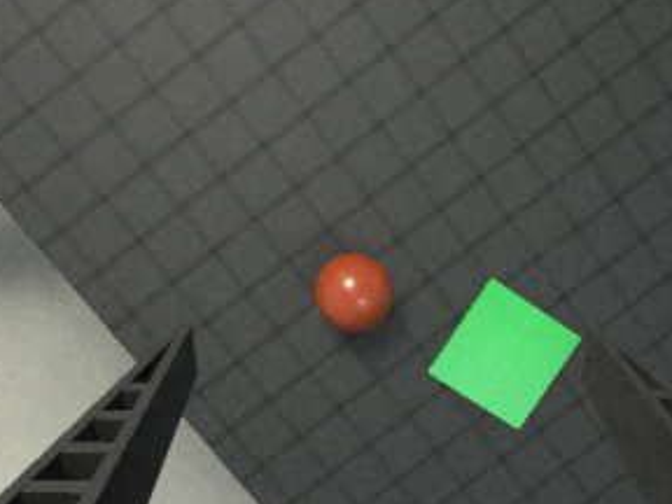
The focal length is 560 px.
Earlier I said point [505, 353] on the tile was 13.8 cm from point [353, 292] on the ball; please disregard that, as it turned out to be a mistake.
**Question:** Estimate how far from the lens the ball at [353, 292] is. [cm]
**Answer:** 38

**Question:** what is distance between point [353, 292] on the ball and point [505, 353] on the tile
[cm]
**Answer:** 14.8

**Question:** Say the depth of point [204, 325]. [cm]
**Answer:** 43.5

